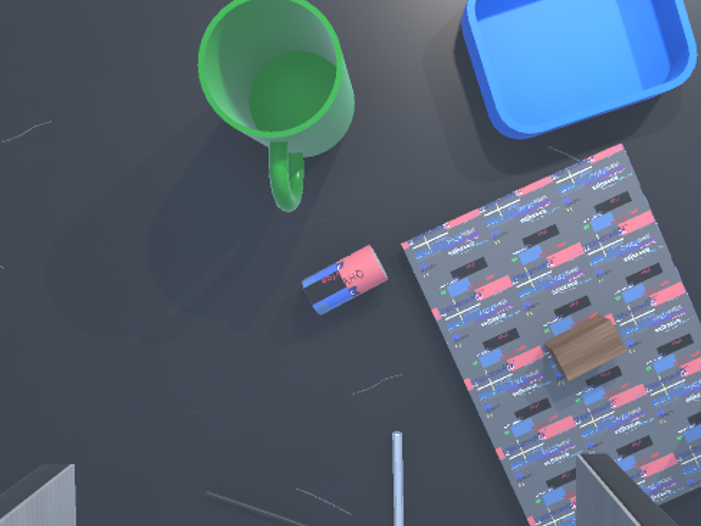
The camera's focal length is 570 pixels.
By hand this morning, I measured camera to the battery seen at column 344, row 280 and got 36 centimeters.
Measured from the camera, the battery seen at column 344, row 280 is 36 centimeters away.
